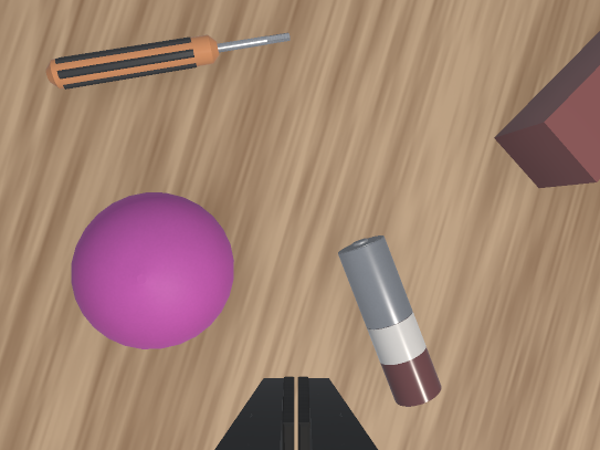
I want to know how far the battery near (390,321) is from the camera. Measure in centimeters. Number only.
20.2
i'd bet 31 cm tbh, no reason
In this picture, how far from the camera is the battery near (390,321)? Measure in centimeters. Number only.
20.2
